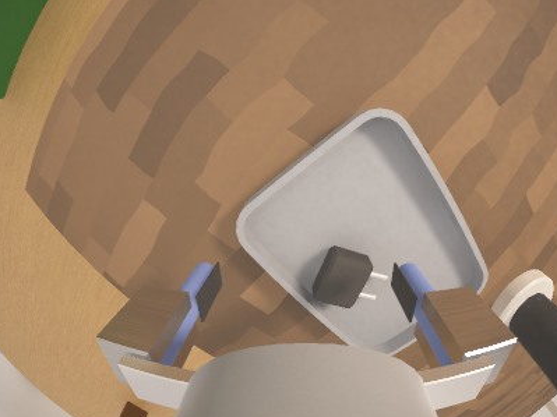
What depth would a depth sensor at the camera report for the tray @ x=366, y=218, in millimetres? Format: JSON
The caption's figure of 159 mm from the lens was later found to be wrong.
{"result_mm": 181}
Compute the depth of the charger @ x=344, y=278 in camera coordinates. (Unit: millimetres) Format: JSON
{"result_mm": 174}
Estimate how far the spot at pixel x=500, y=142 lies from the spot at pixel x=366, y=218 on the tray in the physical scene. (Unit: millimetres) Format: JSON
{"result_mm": 126}
